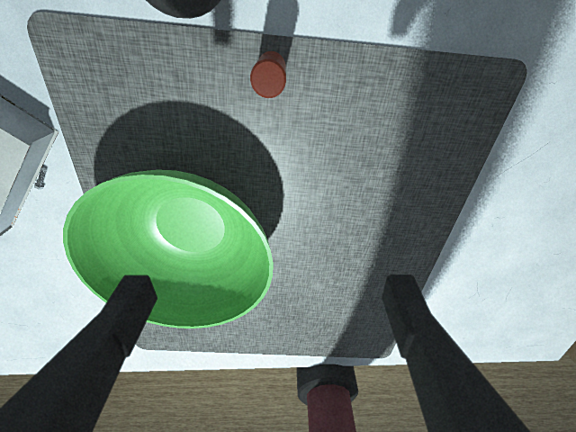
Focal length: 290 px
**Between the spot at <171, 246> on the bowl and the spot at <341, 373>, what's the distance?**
roughly 29.9 cm

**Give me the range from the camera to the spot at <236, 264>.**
Approximately 28.7 cm.

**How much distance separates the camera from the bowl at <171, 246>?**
It's about 28.9 cm away.

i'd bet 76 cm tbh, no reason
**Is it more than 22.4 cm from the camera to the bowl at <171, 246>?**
yes

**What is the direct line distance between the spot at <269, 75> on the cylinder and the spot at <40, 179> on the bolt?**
About 22.5 cm.

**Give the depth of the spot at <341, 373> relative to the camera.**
I'd say 41.3 cm.

